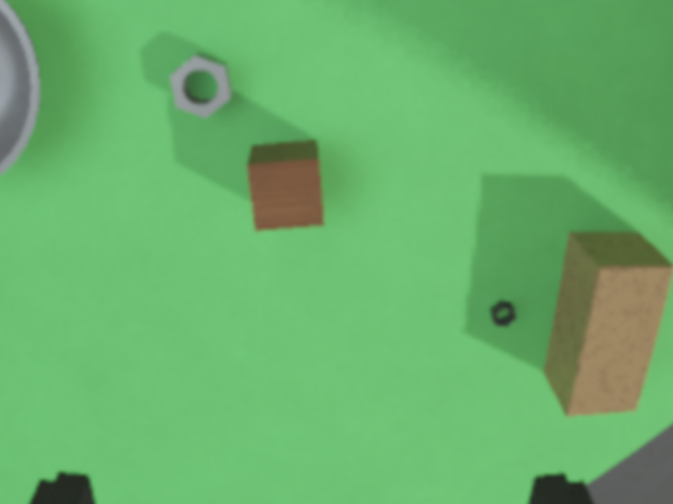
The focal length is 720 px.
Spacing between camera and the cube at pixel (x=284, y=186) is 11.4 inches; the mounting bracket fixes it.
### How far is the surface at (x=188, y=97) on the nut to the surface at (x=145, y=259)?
3.3 inches

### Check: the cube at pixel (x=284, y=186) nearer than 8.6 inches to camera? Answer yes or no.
no

